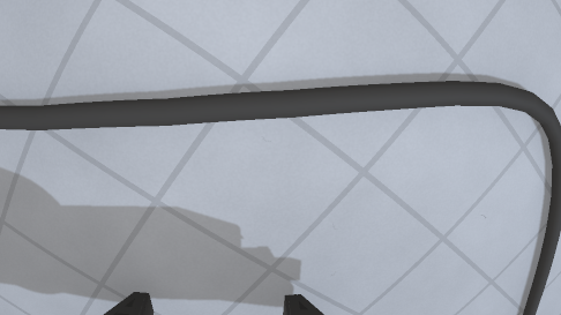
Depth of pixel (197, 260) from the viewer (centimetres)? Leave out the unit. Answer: 10.6
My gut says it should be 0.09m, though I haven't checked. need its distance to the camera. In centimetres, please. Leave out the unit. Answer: 10.6
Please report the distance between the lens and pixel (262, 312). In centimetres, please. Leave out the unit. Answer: 11.7
